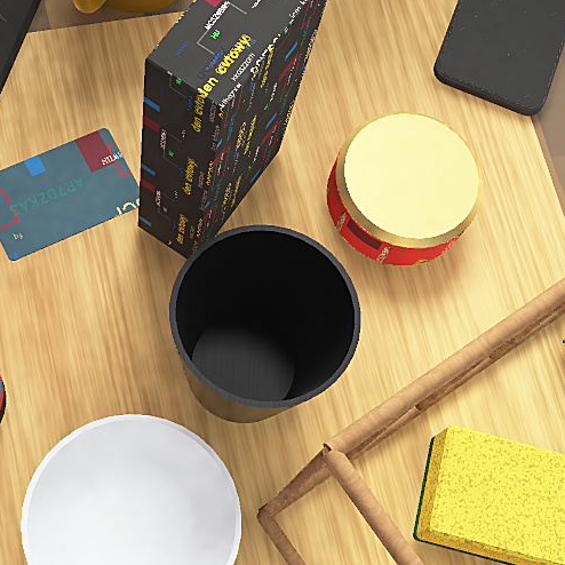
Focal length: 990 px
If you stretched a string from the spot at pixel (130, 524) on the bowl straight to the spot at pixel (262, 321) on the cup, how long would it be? 135 mm
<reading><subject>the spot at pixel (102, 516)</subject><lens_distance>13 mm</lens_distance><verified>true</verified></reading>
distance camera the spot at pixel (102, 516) About 505 mm, going by the photo. Is 13 mm a typo?
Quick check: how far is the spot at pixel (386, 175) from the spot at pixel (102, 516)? 244 mm
